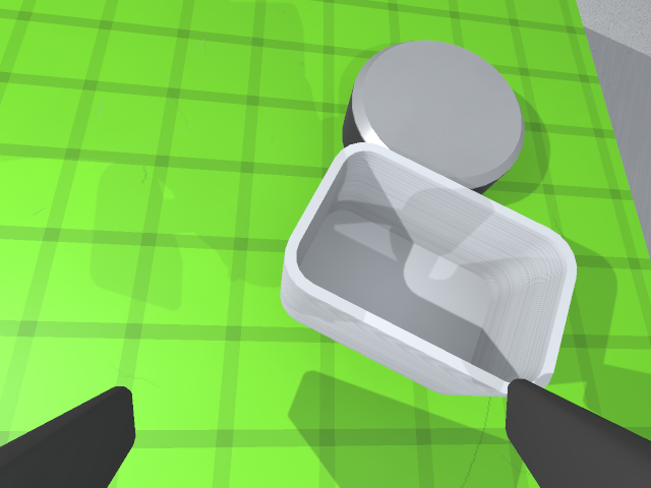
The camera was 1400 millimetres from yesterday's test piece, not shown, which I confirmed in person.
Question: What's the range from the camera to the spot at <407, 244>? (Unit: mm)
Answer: The spot at <407, 244> sits about 194 millimetres away.

